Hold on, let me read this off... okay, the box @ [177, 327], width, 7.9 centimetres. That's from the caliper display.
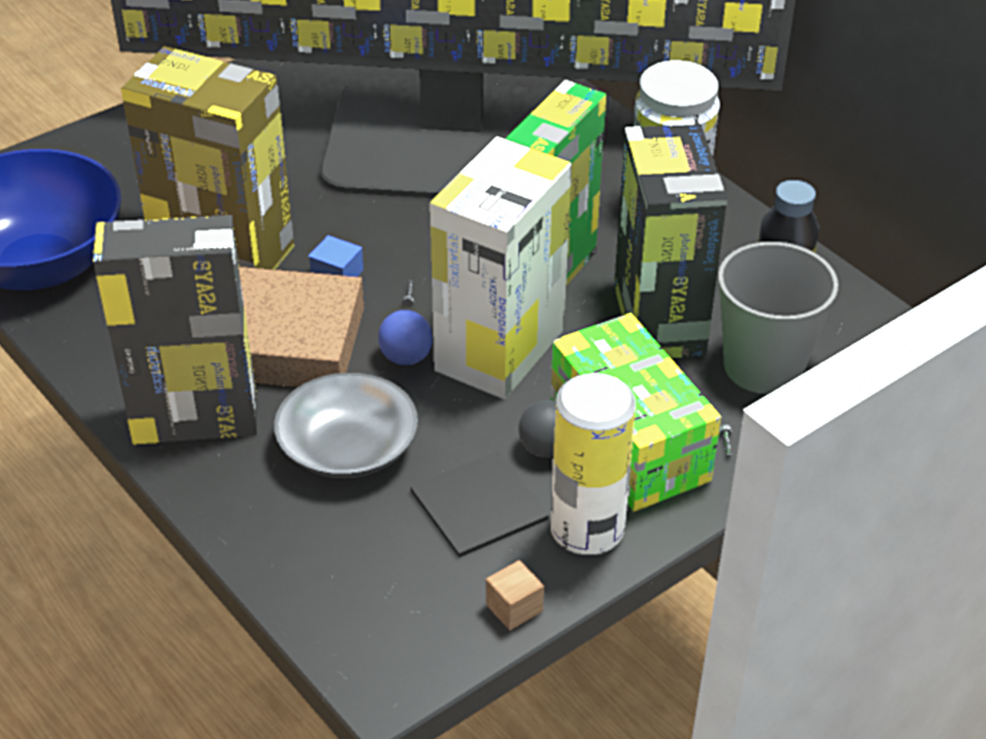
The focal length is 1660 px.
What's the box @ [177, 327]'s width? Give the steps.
Real size = 7.9 cm (as stated)
So the width is 7.9 cm.
